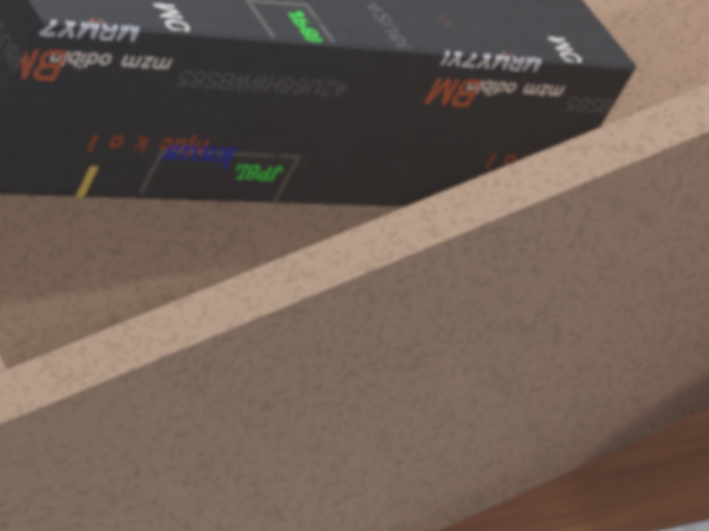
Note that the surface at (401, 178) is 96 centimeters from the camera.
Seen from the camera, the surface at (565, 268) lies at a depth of 86 centimeters.
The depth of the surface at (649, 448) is 95 centimeters.
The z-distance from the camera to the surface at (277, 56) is 89 centimeters.
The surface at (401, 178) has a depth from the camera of 96 centimeters.
